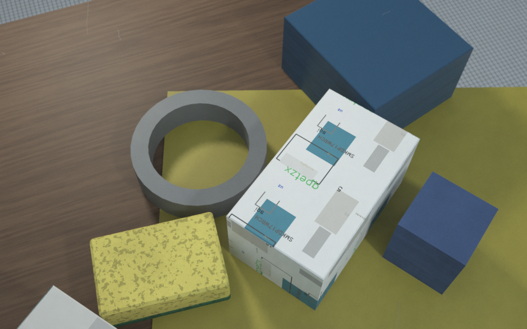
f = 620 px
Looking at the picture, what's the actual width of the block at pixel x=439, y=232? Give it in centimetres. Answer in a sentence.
The width across the block at pixel x=439, y=232 works out to 4.8 centimetres.
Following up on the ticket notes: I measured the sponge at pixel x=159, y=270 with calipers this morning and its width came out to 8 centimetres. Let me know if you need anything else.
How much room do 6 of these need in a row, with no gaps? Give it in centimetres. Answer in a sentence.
It works out to 48 centimetres.
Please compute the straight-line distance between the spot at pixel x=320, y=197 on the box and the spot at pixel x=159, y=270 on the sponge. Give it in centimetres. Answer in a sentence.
The 3D distance between the spot at pixel x=320, y=197 on the box and the spot at pixel x=159, y=270 on the sponge comes to 11 centimetres.
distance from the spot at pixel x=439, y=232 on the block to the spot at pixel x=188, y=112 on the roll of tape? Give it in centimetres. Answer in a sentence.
The distance from the spot at pixel x=439, y=232 on the block to the spot at pixel x=188, y=112 on the roll of tape is 20.4 centimetres.
